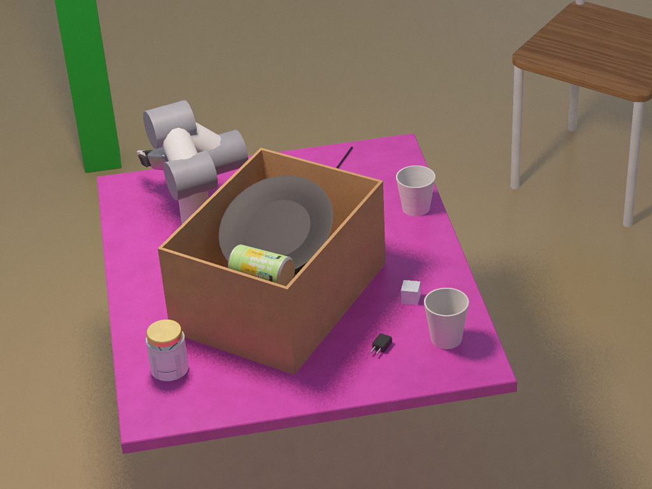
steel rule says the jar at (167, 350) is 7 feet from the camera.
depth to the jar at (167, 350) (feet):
7
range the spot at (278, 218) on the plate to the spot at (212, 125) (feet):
5
